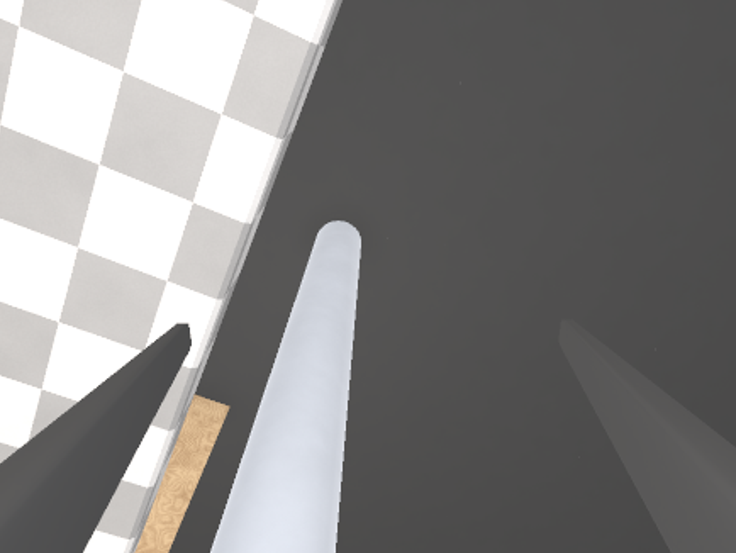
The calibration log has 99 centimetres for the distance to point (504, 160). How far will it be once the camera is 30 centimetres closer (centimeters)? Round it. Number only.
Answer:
69
